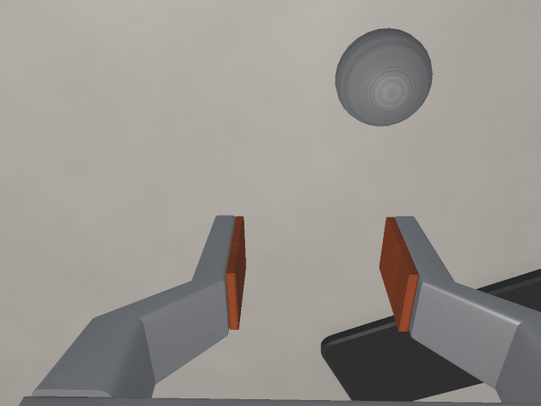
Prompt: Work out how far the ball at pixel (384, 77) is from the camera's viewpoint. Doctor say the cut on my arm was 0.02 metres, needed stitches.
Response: I'd say 0.157 metres.

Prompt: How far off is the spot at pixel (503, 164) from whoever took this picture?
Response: Depth: 0.213 metres.

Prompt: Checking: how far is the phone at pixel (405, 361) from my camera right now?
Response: Depth: 0.277 metres.

